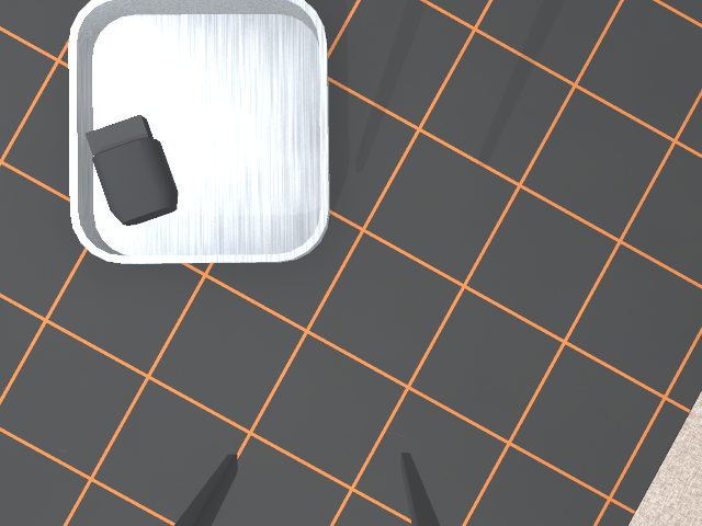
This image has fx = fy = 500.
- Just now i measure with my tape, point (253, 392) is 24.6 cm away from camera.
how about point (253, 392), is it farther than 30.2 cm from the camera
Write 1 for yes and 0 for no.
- 0
